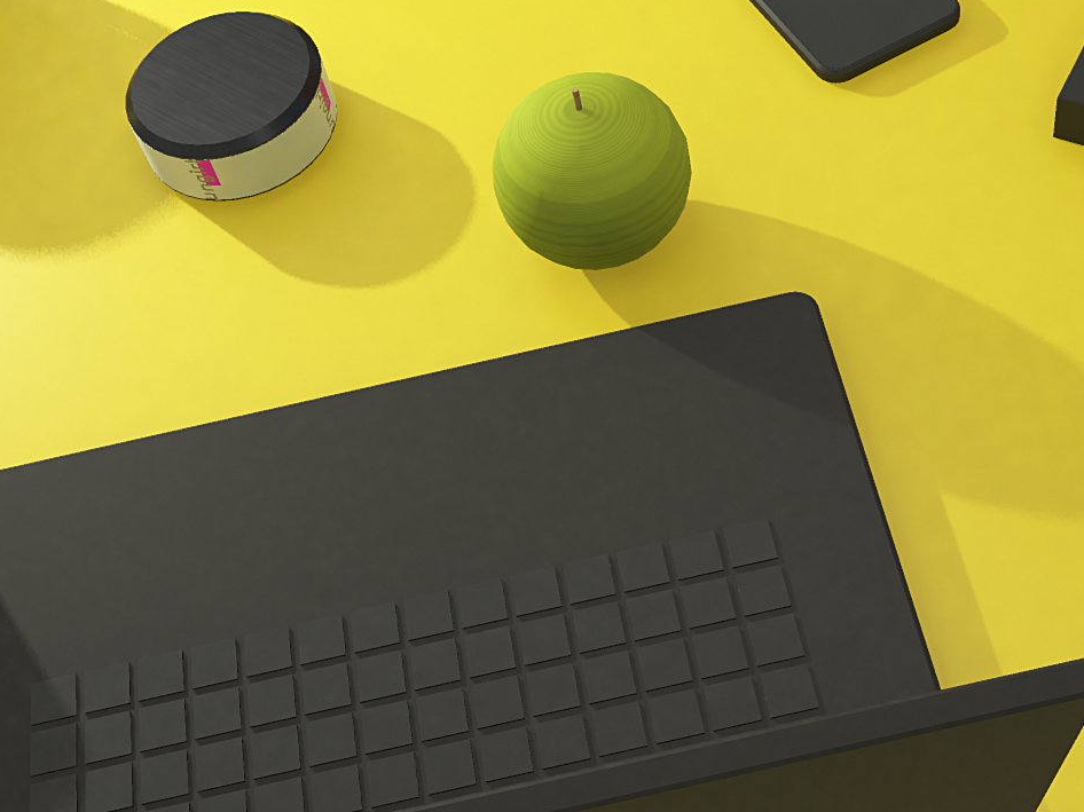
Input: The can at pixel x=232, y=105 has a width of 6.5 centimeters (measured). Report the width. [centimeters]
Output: 6.5 cm.
